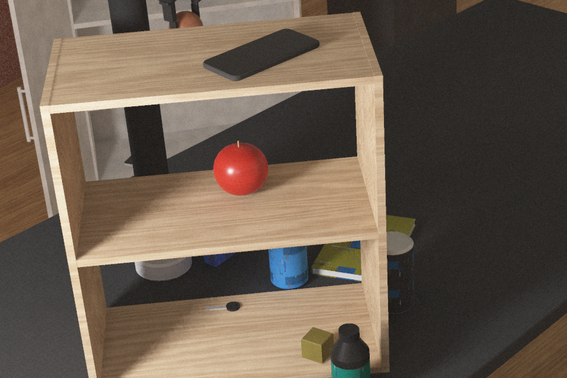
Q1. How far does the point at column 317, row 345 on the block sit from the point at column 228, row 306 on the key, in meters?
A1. 0.2 m

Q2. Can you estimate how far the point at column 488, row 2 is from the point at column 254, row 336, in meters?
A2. 1.5 m

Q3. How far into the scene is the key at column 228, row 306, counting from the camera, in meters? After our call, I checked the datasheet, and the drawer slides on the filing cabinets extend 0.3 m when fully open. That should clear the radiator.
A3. 2 m

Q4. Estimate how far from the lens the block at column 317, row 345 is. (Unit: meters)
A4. 1.8 m

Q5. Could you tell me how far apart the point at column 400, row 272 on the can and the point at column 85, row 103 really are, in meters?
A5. 0.6 m

